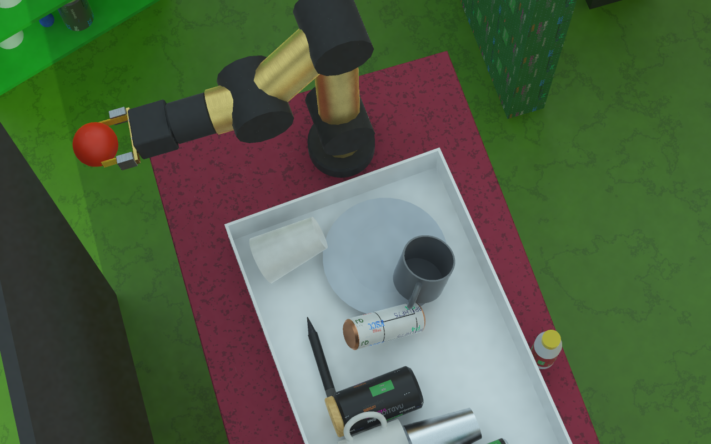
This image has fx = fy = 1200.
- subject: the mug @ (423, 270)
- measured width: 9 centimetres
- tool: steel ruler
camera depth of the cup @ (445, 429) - 200 centimetres
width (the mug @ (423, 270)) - 9 centimetres
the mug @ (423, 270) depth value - 215 centimetres
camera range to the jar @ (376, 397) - 202 centimetres
